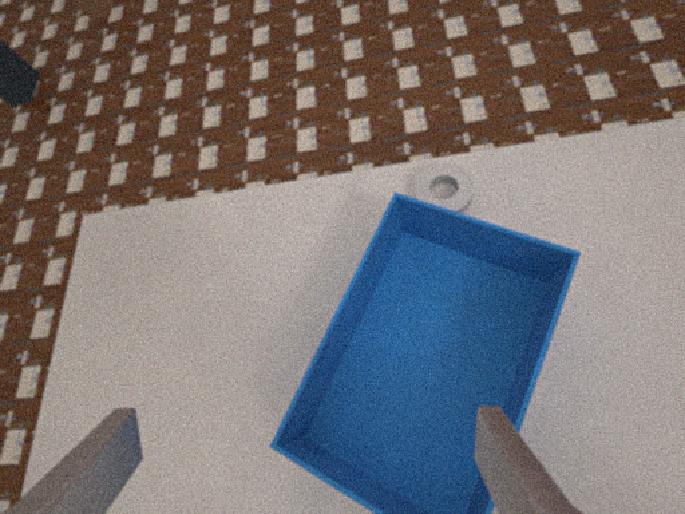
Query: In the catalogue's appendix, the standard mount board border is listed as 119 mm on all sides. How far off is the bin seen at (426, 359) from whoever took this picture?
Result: I'd say 399 mm.
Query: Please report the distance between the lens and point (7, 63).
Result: Depth: 2058 mm.
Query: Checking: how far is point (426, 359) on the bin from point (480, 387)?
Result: About 57 mm apart.
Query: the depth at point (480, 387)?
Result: 379 mm or so.
